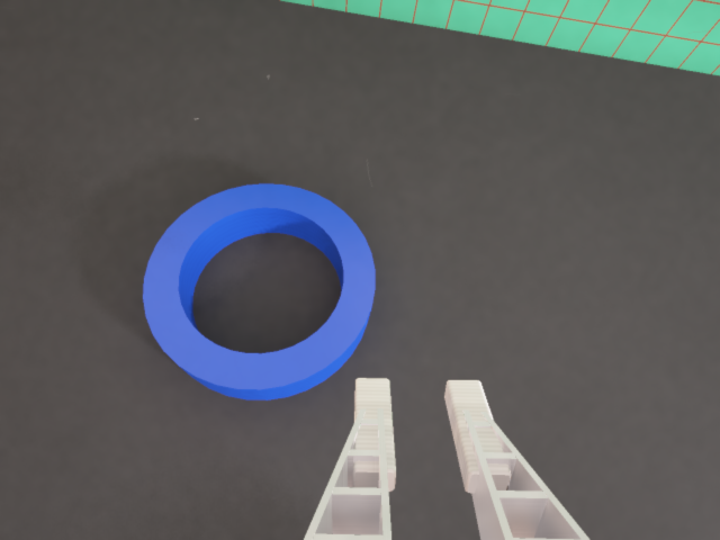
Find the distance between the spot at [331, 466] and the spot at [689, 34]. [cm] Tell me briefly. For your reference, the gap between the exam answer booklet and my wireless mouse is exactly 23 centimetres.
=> ~45.8 cm
